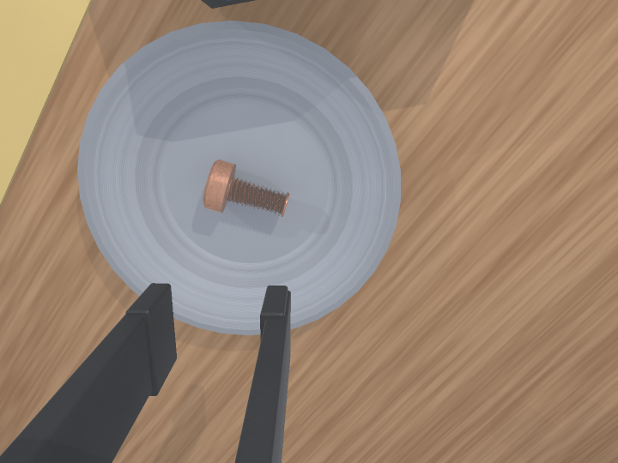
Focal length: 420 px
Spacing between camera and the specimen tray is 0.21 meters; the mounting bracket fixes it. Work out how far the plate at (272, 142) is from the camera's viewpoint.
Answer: 0.19 meters
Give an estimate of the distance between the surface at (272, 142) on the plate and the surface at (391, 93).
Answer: 0.06 meters
